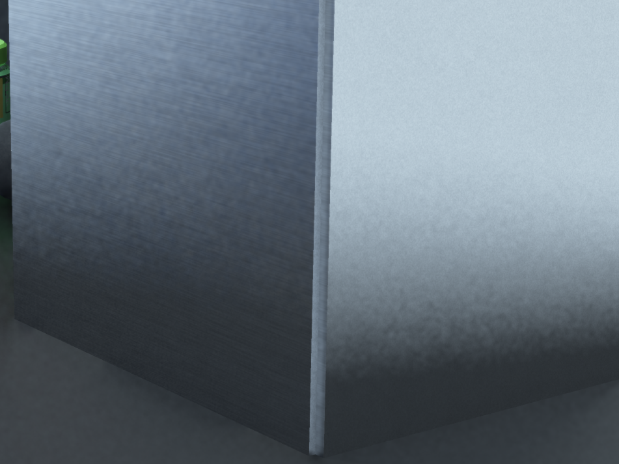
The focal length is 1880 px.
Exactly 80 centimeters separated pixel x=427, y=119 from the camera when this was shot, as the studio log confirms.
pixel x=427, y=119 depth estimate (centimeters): 80
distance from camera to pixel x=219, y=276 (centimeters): 83.8
